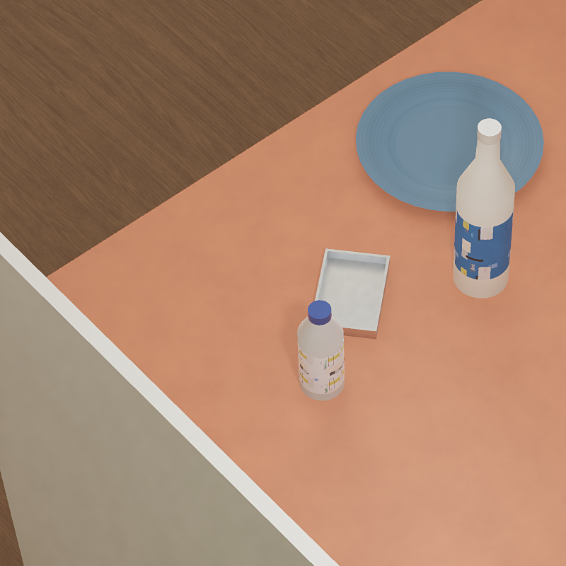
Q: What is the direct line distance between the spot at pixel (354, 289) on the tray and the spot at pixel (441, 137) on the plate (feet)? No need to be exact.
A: about 1 ft
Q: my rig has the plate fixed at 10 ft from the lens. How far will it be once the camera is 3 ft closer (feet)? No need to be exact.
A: 7 ft
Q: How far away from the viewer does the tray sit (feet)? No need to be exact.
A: about 9 ft
